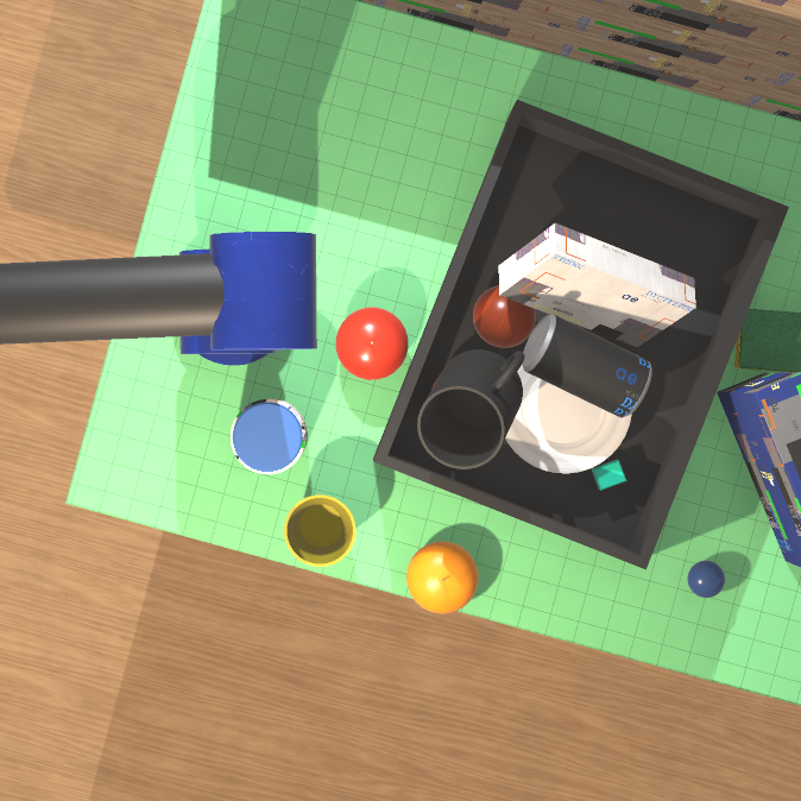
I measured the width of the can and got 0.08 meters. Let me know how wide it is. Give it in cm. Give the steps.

Actual size = 8.0 cm (given)
So the width is 8.0 cm.
